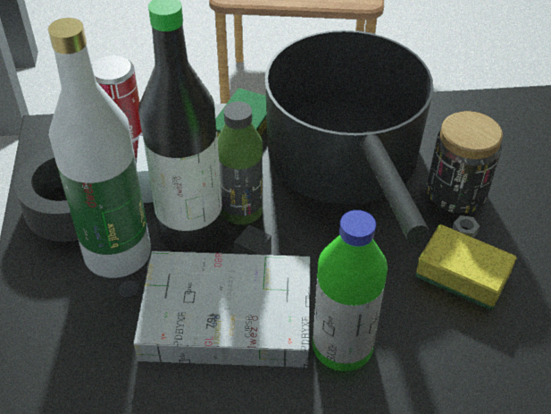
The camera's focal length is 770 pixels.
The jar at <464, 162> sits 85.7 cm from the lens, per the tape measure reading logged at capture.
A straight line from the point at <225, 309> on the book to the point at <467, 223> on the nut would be 31.2 cm long.
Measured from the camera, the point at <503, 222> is 91.3 cm away.
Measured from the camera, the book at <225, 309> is 78.7 cm away.
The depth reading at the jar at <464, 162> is 85.7 cm.
